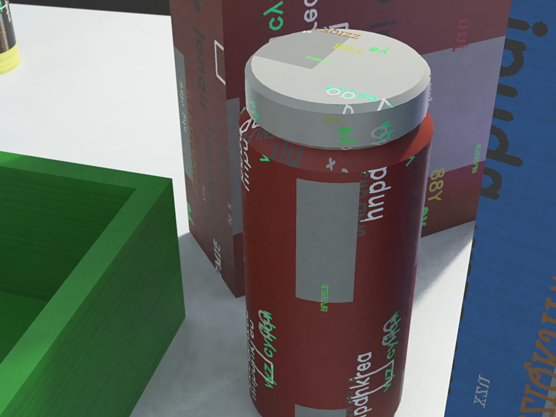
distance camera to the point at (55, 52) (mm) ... 613
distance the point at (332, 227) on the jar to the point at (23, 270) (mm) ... 181
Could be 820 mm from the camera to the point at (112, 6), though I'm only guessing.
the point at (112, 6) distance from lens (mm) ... 825
